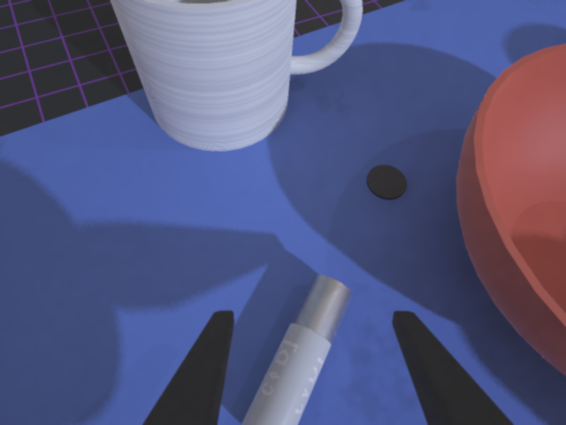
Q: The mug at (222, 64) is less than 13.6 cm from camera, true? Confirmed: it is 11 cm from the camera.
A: yes
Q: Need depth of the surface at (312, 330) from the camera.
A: 10.2 cm
